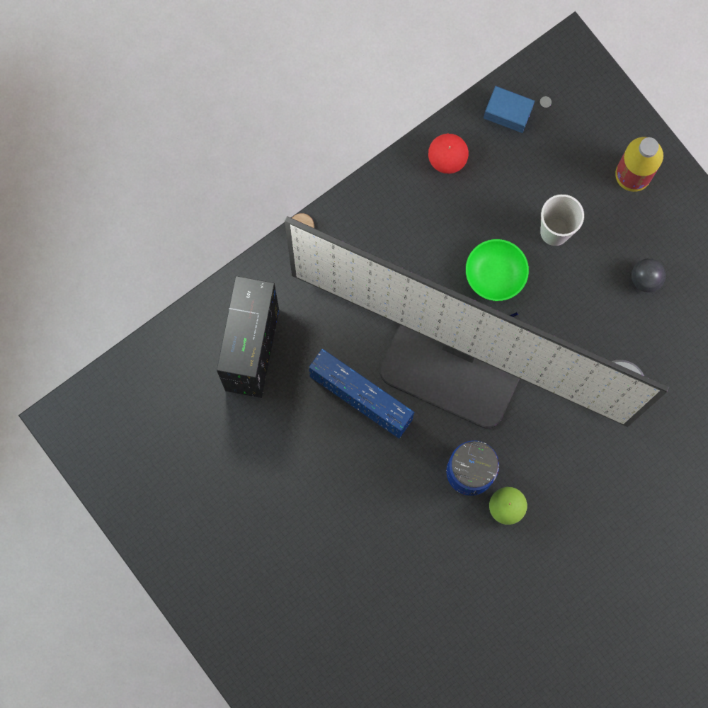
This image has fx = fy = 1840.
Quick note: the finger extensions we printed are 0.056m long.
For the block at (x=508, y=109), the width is 0.07m.
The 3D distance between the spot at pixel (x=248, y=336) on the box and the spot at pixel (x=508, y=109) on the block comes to 0.62m.
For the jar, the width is 0.08m.
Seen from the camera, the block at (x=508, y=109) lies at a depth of 3.1m.
